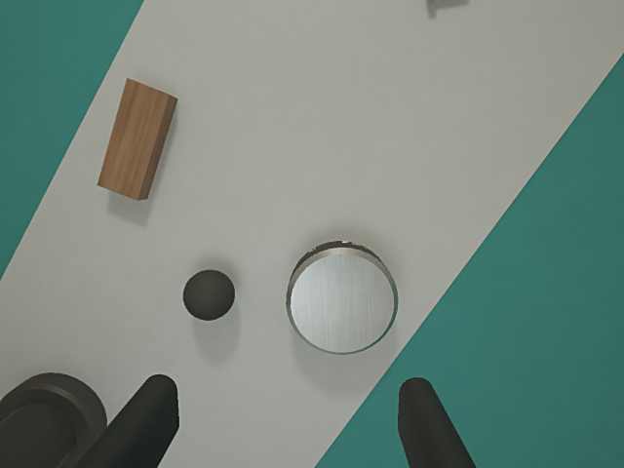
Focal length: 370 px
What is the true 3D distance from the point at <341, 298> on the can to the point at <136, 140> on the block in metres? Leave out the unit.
0.193
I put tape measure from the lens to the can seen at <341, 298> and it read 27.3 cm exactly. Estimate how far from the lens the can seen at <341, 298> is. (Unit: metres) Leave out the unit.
0.273
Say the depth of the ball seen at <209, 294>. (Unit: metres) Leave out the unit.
0.271
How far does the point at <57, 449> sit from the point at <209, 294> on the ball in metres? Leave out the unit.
0.179
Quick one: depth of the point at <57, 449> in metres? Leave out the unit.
0.291
